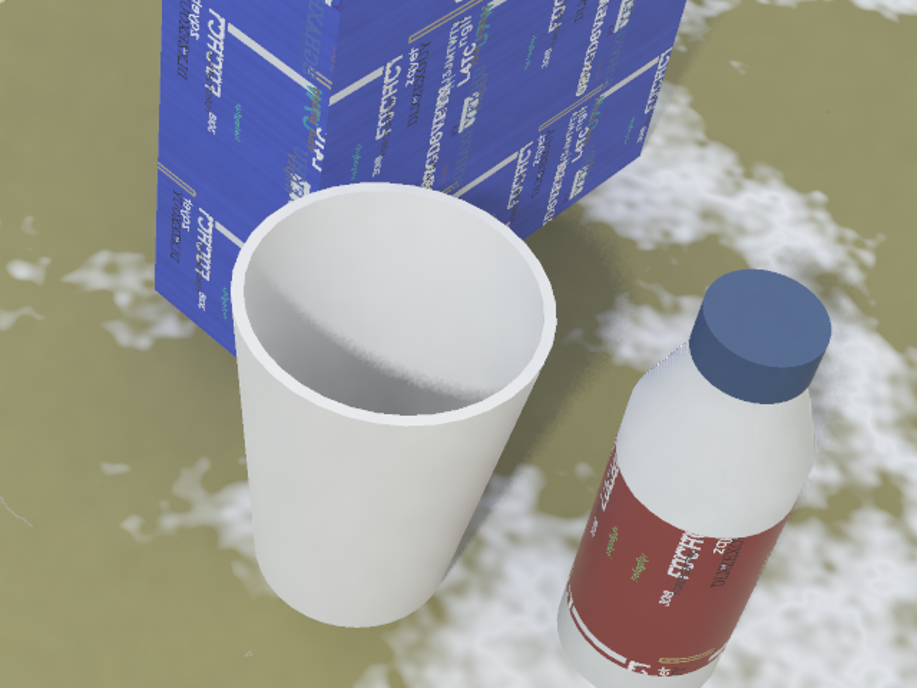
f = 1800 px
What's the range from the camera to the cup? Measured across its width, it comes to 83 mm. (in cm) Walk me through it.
Physical size ≈ 8.3 cm, as given
Edge pixels: (242, 416), (530, 389)
Size in the image = sqrt((530 - 242)^2 + (416 - 389)^2) = 289 px
Depth = focal length * physical size / size in the image = 1800 * 8.3 / 289 = 51.7 cm
